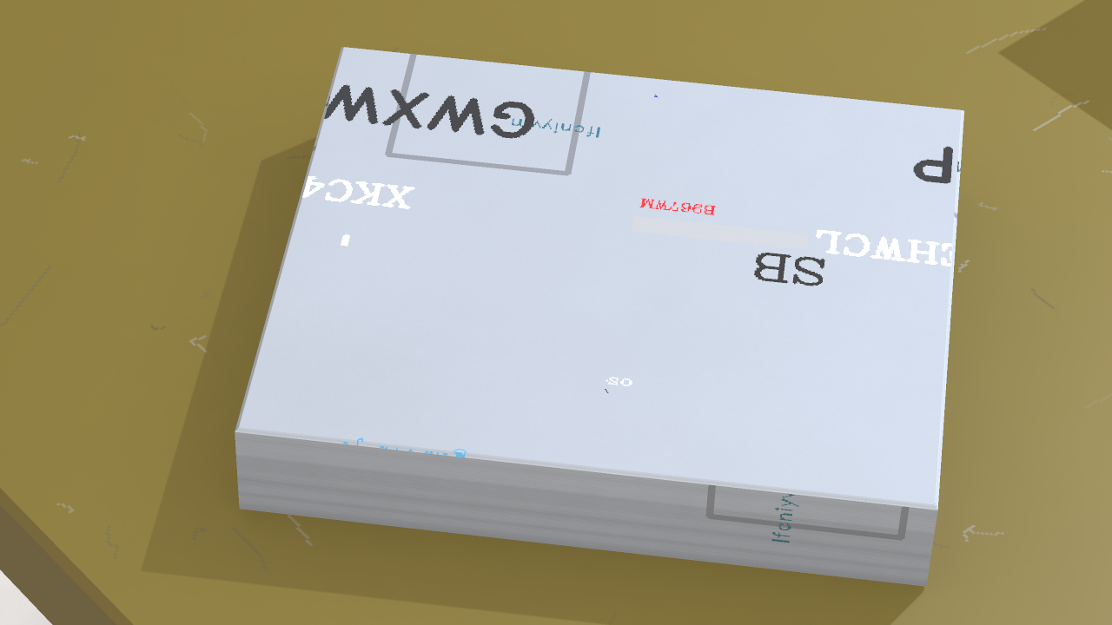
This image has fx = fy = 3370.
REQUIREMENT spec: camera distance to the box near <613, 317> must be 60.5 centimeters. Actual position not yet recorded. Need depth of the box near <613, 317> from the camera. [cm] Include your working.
Physical size ≈ 15.5 cm
Opposite edges: (278, 274), (947, 348)
Size in pixels = √((947 - 278)² + (348 - 274)²) = 673 px
Distance = focal length · physical size / size in pixels = 3370 · 15.5 / 673 = 77.6 cm
